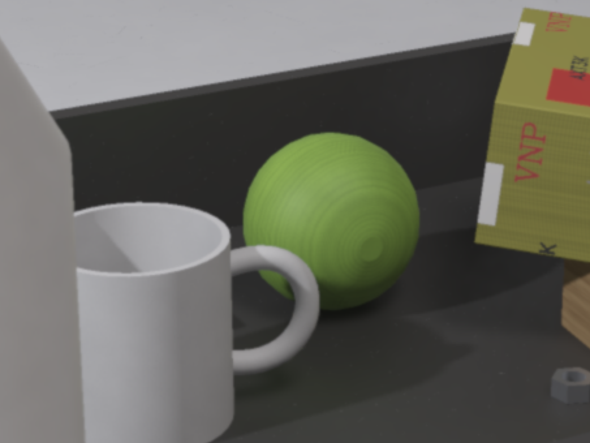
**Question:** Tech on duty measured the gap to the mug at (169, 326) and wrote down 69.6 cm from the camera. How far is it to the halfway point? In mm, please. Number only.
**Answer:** 348

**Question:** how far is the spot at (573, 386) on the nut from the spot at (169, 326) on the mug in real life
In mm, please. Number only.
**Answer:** 150

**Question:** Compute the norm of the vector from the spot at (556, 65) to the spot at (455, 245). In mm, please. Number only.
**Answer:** 126

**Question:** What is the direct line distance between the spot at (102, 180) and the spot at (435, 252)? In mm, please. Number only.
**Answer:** 143

